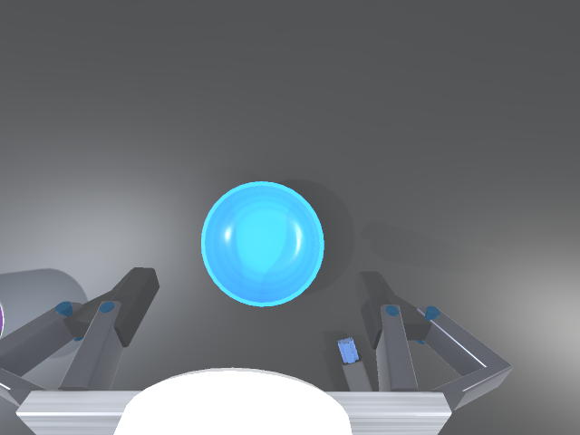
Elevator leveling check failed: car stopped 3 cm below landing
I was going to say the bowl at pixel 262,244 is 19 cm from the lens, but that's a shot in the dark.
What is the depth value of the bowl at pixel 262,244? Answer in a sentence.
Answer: The camera is separated from the bowl at pixel 262,244 by 22.3 cm.
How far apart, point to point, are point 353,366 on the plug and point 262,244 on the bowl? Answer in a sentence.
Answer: Taking depth into account, point 353,366 on the plug and point 262,244 on the bowl are 11.6 cm apart.
